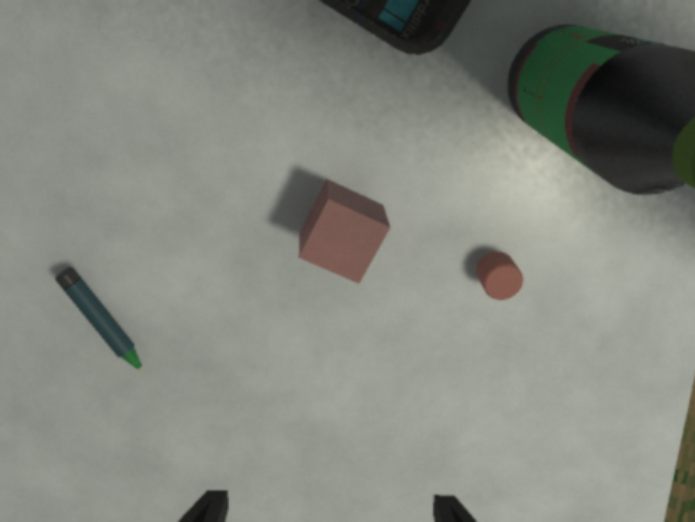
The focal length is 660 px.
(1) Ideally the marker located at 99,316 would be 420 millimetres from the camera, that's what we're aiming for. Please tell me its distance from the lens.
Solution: 422 millimetres.
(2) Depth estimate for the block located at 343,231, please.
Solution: 378 millimetres.
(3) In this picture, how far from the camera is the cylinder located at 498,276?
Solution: 414 millimetres.
